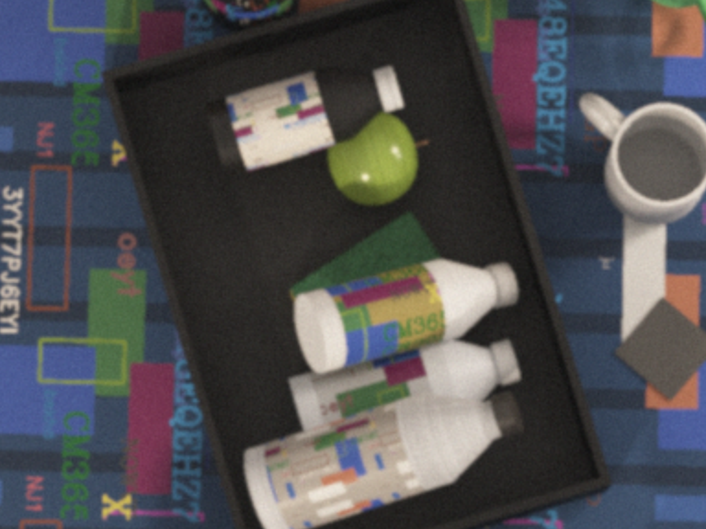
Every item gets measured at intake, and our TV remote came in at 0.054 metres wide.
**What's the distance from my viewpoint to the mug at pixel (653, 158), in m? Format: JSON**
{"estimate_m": 3.36}

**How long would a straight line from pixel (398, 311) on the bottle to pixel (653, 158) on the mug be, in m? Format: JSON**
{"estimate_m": 0.24}

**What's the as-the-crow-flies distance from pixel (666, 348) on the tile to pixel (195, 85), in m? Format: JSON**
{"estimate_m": 0.39}

